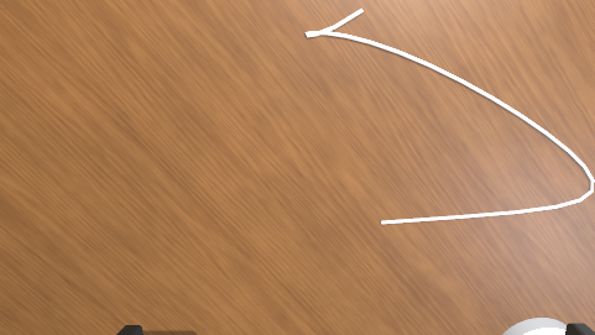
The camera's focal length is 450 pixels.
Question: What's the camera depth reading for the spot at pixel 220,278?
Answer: 432 millimetres

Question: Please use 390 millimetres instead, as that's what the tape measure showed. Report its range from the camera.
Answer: 390 millimetres

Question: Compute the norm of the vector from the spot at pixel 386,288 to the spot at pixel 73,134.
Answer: 287 millimetres

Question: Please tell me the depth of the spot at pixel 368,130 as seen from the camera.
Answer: 350 millimetres

